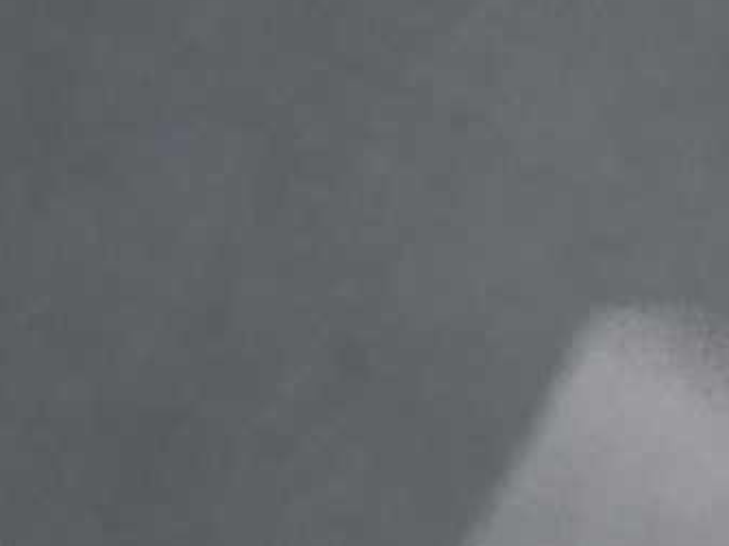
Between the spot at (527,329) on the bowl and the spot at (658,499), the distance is 2.6 centimetres.
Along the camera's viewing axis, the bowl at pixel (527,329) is 11.3 centimetres out.
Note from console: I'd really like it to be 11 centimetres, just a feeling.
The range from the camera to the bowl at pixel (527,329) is 11.3 centimetres.
